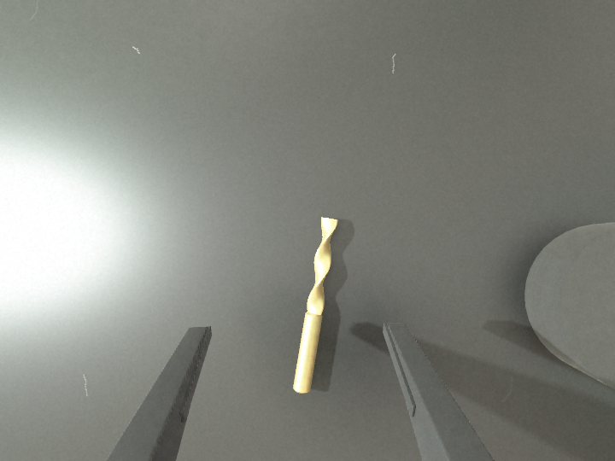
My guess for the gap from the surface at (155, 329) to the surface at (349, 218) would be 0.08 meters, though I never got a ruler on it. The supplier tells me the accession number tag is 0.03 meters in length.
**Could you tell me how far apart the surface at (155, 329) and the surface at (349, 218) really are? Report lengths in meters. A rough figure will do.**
~0.11 meters

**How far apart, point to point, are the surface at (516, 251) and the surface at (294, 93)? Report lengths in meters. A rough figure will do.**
~0.12 meters

